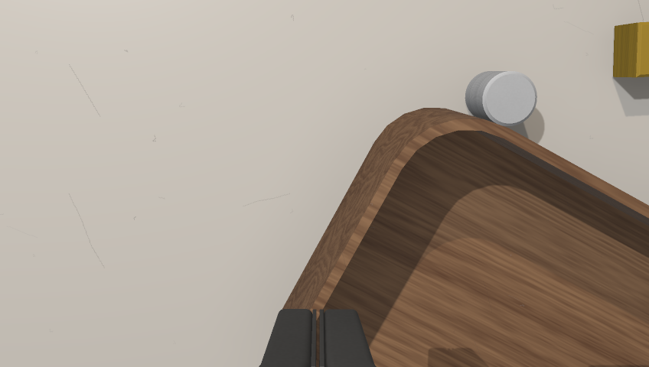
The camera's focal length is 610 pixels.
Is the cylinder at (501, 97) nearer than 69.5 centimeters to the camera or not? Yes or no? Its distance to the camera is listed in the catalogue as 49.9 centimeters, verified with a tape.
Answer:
yes
